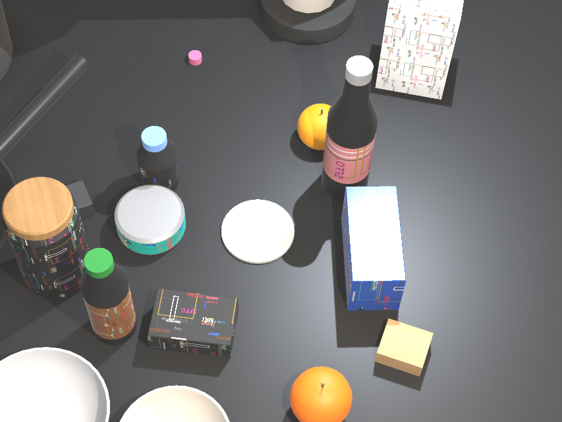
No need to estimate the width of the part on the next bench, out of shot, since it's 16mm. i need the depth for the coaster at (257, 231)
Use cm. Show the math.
Real span ≈ 9.0 cm
Edges: (221, 231), (294, 231)
Apparent span = 294 - 221 = 73 px
Focal length ≈ 1050 px
Depth = focal length × real span / apparent span = 1050 × 9.0 / 73 = 129.5 cm
